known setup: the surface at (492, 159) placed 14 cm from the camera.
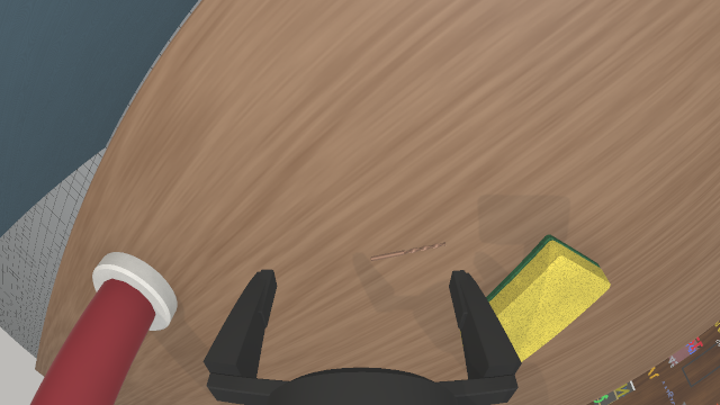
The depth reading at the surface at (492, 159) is 14 cm.
